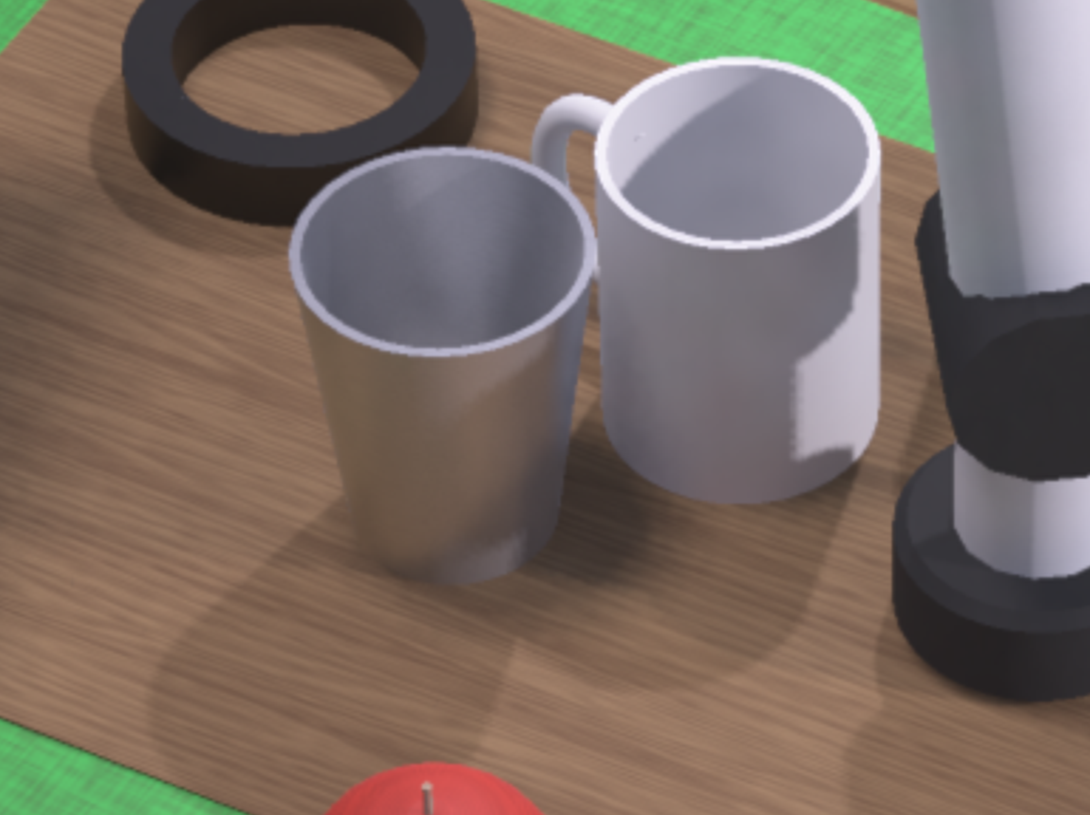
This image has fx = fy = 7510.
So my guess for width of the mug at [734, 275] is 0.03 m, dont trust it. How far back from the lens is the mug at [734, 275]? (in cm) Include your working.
Actual span ≈ 8.1 cm
Endpoints: (601, 317), (880, 242)
Span in pixels = √((880 − 601)² + (317 − 242)²) = 289 px
Distance from the camera = focal length × actual span / span in pixels = 7510 × 8.1 / 289 = 210.5 cm
